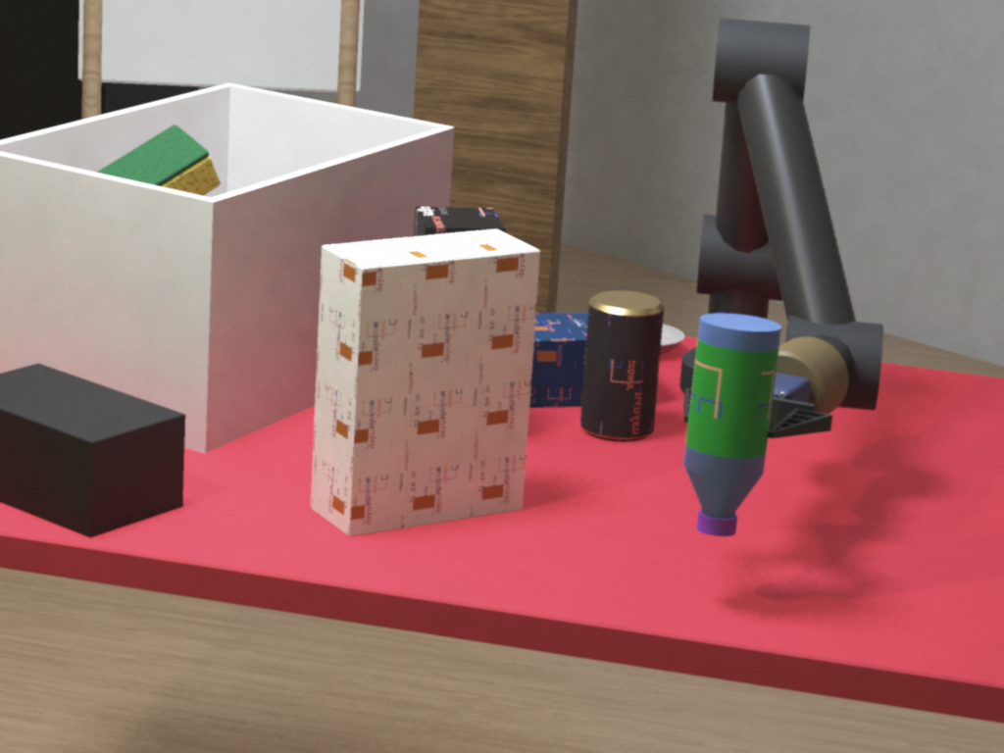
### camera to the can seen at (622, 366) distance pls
About 2.4m.

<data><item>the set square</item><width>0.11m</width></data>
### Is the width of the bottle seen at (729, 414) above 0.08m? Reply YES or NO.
NO

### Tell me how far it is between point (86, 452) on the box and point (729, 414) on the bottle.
I'd say 0.5m.

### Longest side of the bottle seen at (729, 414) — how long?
It's 0.17m long.

